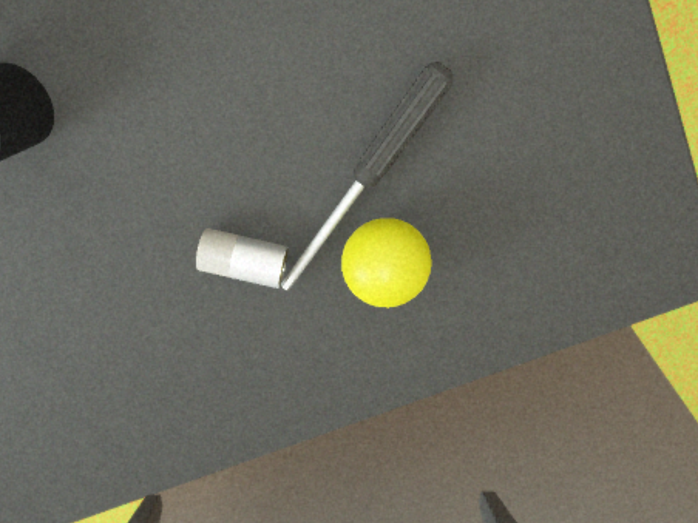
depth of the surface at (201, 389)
15.3 in.
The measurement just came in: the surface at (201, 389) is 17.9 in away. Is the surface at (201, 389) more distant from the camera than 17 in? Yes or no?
Yes.
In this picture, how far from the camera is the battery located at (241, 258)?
14.3 in.
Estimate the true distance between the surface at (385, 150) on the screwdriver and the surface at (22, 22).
9.3 in.
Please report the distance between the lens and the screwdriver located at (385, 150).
13.2 in.
